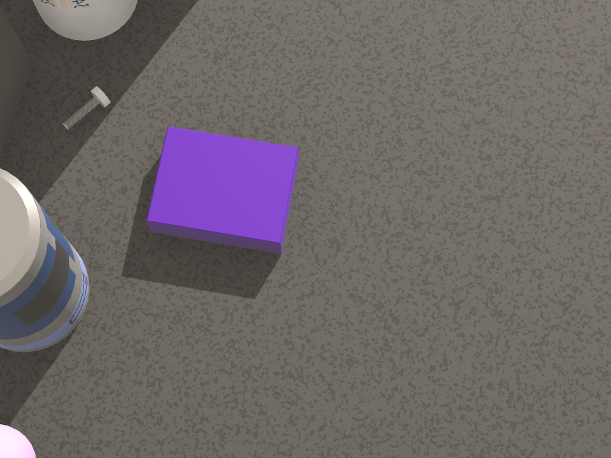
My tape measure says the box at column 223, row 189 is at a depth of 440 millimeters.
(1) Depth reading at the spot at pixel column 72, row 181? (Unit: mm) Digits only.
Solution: 458
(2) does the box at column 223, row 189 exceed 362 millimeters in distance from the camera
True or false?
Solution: true
